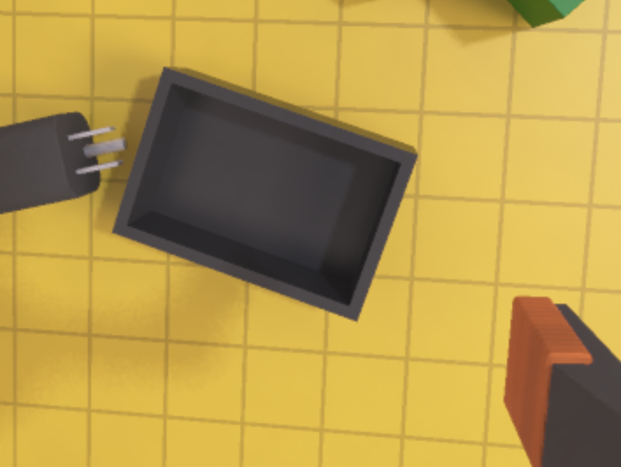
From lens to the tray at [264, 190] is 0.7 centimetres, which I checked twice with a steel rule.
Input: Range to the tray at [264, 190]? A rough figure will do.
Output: 0.7 centimetres can't be right. It looks like about 32 centimetres.
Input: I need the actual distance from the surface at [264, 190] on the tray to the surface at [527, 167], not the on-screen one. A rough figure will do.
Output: Approximately 10 centimetres.
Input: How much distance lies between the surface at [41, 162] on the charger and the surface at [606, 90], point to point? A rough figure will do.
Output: Approximately 20 centimetres.
